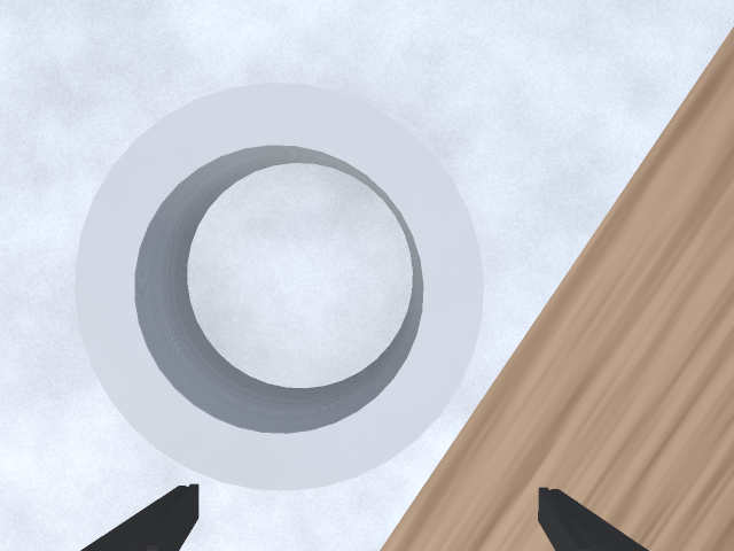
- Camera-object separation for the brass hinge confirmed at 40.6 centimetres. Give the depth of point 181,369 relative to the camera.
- It's about 18.3 centimetres away.
